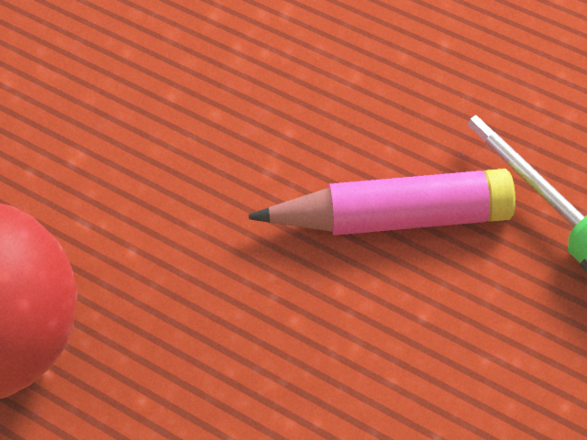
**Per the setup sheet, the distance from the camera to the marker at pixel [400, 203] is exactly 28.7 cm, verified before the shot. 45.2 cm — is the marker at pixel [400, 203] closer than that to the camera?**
Yes.

